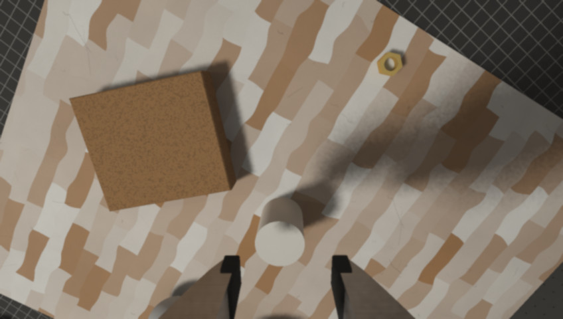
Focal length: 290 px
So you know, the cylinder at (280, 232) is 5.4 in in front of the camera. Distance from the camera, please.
5.4 in.
